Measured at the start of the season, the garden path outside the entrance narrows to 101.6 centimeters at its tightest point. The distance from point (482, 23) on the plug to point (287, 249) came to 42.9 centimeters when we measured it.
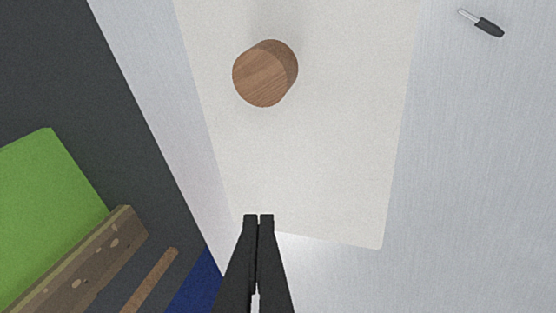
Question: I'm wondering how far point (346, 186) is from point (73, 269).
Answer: It comes to 202.2 centimeters.

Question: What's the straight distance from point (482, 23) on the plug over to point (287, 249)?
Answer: I'll go with the given 42.9 centimeters.

